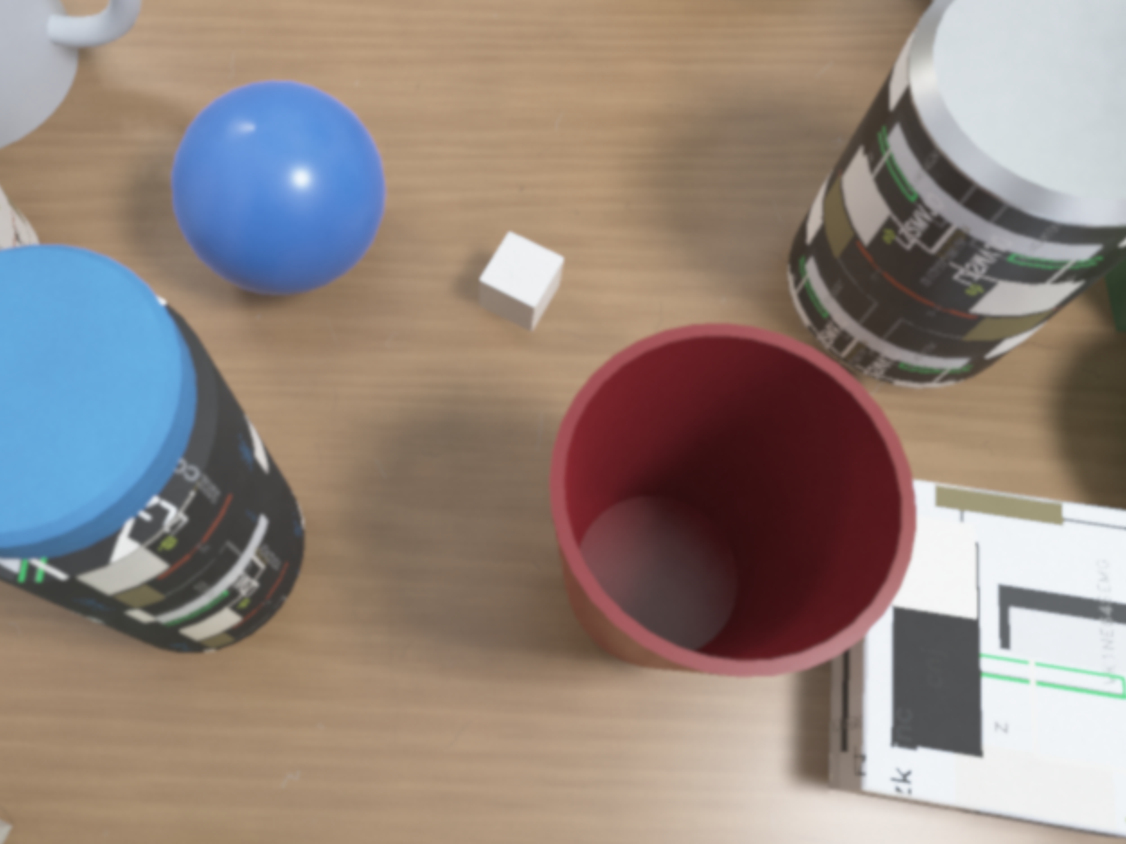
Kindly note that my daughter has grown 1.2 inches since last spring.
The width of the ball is 2.4 inches.
